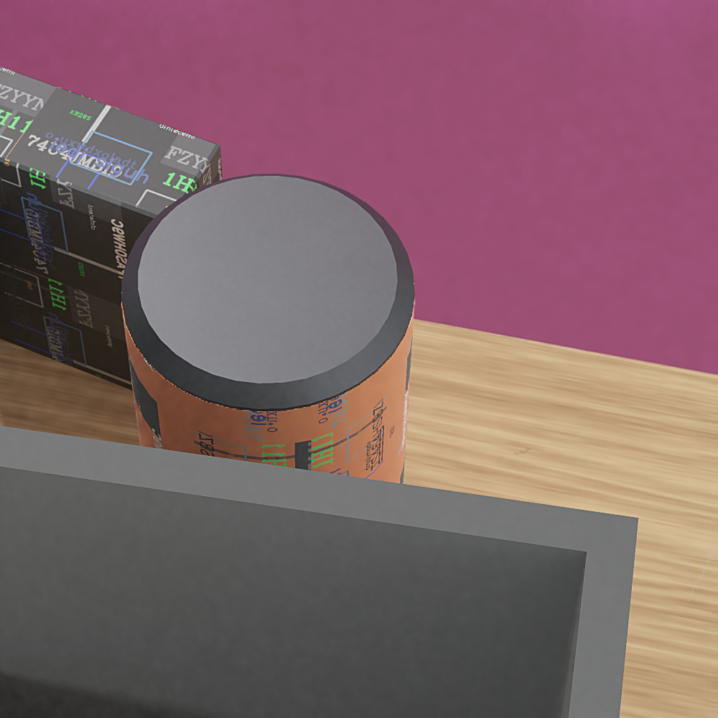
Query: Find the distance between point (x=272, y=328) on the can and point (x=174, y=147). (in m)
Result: 0.093 meters.
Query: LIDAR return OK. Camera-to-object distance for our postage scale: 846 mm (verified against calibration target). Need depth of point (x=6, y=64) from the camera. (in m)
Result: 0.918 meters.
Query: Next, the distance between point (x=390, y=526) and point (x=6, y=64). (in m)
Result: 0.587 meters.
